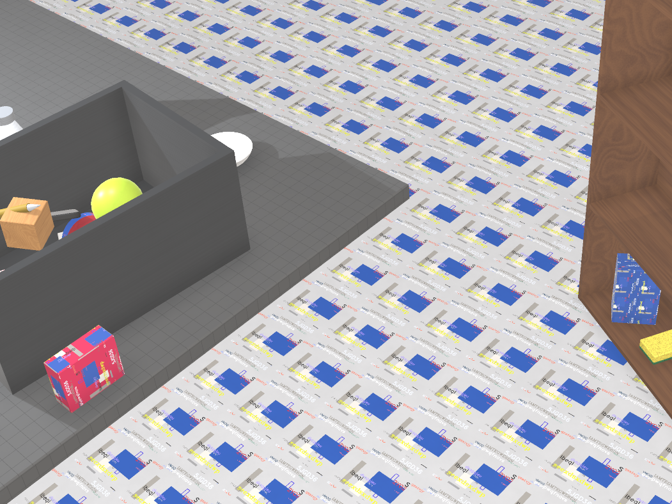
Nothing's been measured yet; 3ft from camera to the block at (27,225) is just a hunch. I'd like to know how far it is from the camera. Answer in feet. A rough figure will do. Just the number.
5

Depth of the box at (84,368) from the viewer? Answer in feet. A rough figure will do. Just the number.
4

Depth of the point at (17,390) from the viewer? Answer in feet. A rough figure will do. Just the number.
5

